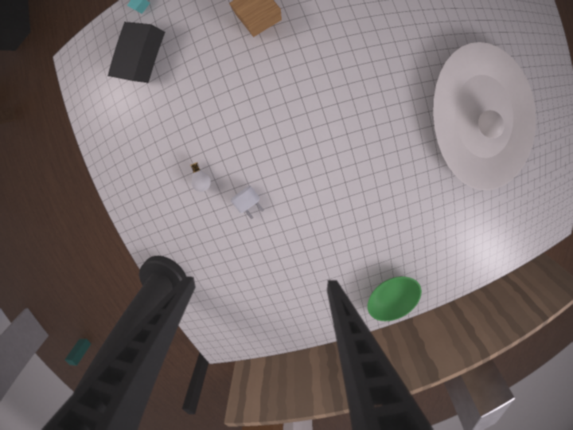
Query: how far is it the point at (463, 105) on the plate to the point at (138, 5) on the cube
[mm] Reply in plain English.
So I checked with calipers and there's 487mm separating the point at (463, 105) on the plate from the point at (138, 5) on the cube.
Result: 487mm, as you mentioned.
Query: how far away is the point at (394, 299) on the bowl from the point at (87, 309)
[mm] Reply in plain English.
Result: Straight line: 2430mm.
